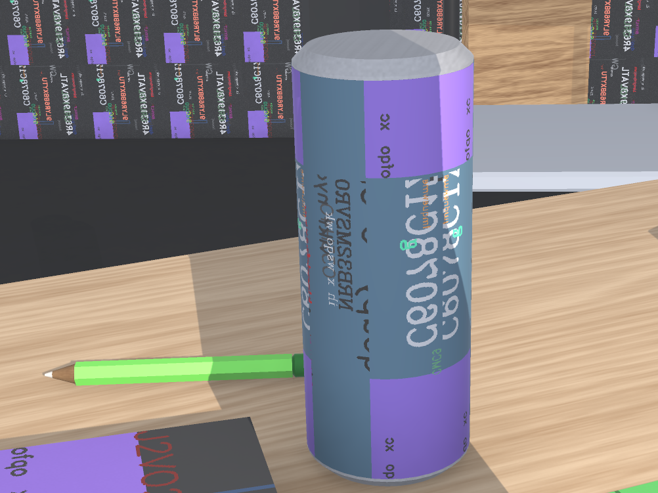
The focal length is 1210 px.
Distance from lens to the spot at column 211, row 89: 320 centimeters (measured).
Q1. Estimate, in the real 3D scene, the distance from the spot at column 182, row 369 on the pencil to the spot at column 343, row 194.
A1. around 11.4 centimeters

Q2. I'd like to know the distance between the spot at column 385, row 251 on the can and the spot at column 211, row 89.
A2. around 294.9 centimeters

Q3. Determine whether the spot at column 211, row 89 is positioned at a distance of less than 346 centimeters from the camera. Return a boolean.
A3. true

